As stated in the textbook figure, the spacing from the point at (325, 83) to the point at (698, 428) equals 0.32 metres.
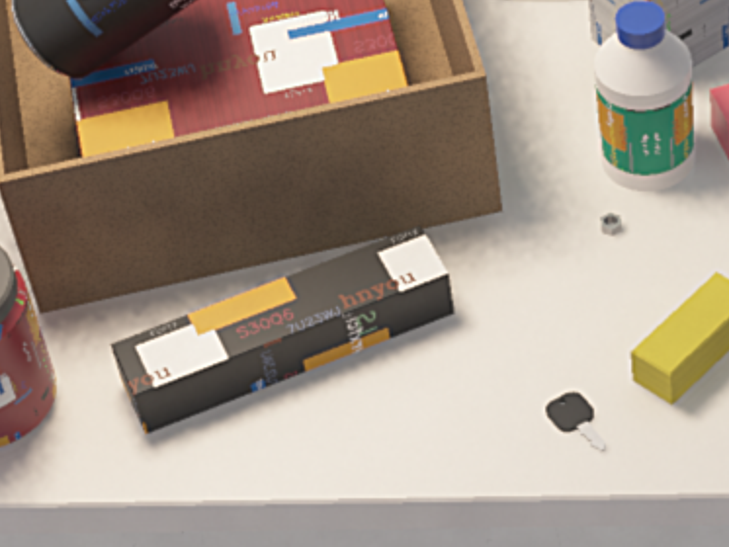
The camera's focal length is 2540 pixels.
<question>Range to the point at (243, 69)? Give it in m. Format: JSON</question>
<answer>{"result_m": 1.55}</answer>
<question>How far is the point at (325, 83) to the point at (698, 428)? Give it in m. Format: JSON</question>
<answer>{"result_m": 0.32}</answer>
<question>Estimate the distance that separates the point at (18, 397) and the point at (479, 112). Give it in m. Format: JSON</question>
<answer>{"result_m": 0.31}</answer>
